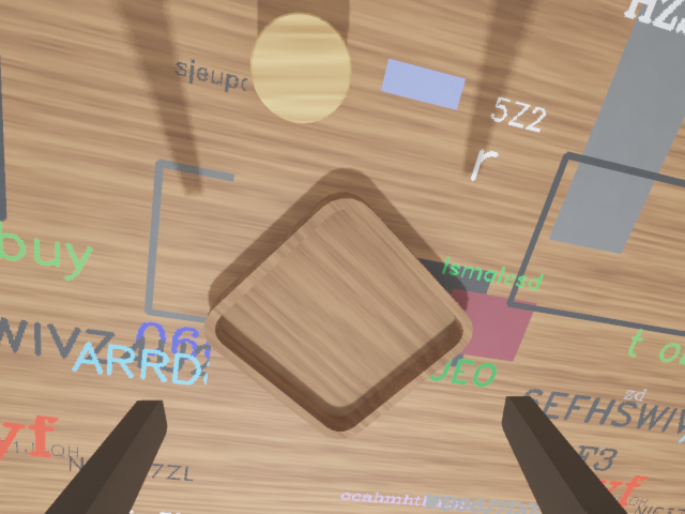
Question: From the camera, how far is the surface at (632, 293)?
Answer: 22 centimeters

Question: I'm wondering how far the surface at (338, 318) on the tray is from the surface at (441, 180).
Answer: 8 centimeters

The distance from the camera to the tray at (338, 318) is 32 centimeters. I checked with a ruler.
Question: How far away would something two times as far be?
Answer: 64 centimeters

